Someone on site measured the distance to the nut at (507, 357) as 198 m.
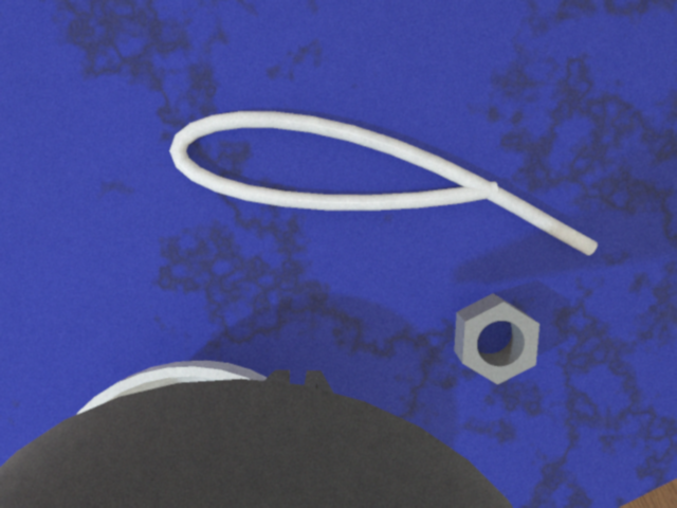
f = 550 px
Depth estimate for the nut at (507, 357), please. It looks closer to 198mm, so I'd double-check that 198 m.
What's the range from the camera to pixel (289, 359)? 206mm or so.
